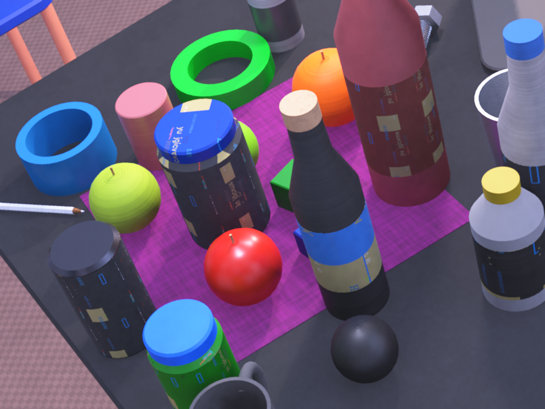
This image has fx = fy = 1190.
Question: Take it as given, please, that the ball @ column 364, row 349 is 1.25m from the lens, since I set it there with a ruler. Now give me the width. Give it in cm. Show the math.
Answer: Distance from the camera ≈ 125.0 cm (as stated)
Edge pixels: (330, 349), (398, 349)
Span in the image = 398 − 330 = 68 px
Physical span = distance from the camera × span in the image ÷ focal length = 125.0 × 68 ÷ 1190 = 7.1 cm
